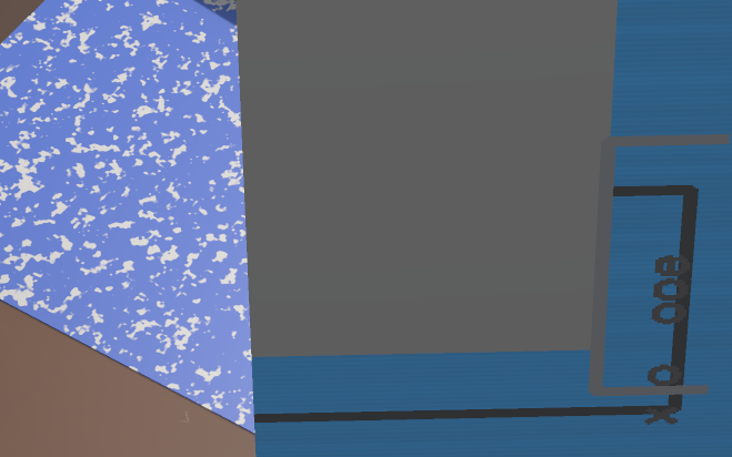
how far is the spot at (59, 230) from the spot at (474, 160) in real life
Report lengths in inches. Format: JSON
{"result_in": 14.9}

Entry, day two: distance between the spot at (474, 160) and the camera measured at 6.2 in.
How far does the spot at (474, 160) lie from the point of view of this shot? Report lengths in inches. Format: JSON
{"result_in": 6.2}

